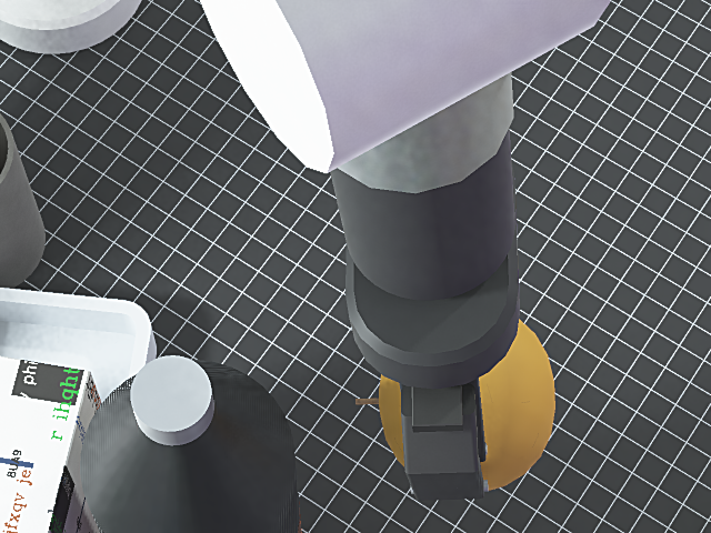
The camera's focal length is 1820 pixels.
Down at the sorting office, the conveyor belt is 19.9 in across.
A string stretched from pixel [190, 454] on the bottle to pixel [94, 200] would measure 15.3 in.
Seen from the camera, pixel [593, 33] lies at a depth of 43.3 in.
